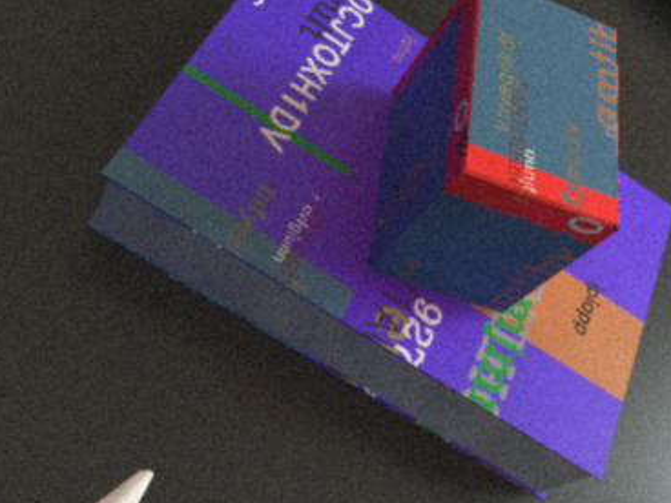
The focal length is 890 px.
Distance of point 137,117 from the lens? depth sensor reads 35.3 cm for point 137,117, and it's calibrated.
It's 35.3 cm away.

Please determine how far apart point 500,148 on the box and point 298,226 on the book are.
It comes to 8.1 cm.

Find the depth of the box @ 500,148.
The depth is 26.5 cm.

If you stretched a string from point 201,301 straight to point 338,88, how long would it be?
It comes to 9.7 cm.

